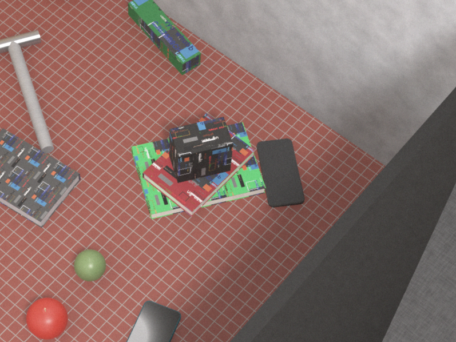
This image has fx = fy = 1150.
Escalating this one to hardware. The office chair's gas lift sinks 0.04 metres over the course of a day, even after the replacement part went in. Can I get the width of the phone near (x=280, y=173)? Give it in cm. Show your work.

Depth: about 214.5 cm
Endpoints: (263, 176), (297, 169)
Size in pixels = sqrt((297 - 263)^2 + (176 - 169)^2) = 35 px
Physical size = depth * size in pixels / focal length = 214.5 * 35 / 1150 = 6.5 cm
